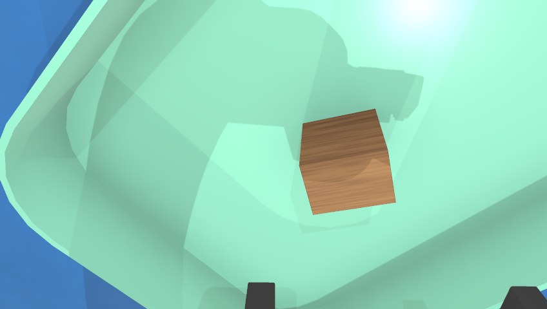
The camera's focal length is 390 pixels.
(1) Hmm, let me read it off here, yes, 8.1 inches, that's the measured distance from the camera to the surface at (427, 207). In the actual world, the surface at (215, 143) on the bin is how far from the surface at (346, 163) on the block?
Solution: 3 inches
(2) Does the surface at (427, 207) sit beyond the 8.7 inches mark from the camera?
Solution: No
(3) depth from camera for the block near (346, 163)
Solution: 6 inches
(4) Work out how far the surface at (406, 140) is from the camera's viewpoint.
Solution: 7.4 inches
